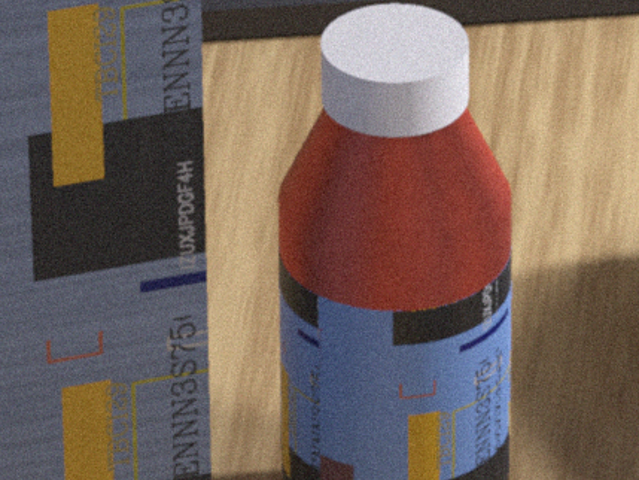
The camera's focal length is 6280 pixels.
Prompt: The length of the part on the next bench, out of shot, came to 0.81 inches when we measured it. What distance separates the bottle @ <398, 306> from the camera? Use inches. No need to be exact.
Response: about 50 inches

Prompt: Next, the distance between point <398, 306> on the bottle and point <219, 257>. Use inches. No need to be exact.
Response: about 6 inches

